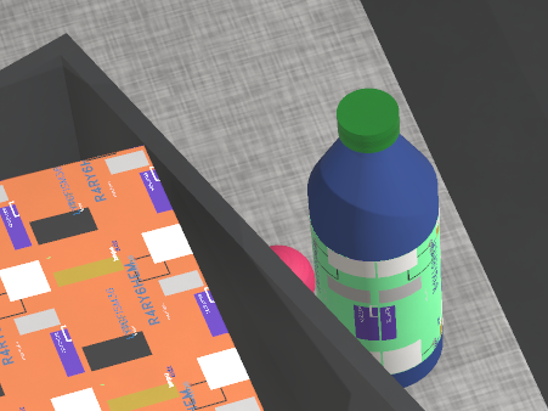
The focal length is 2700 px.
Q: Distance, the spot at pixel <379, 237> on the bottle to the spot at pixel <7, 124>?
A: 20 centimetres
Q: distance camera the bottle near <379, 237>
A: 132 centimetres
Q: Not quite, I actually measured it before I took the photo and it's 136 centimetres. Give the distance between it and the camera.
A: 136 centimetres
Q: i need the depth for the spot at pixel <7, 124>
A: 141 centimetres
